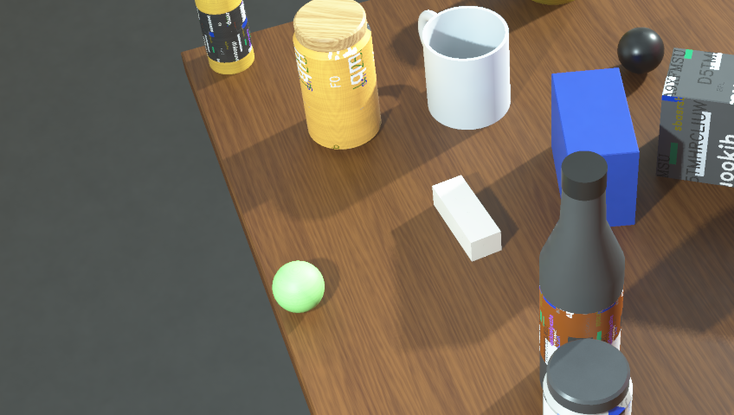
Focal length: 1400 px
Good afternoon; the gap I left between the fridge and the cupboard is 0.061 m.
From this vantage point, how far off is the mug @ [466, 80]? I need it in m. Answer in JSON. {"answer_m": 1.245}
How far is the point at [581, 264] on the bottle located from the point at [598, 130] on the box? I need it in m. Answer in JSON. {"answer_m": 0.223}
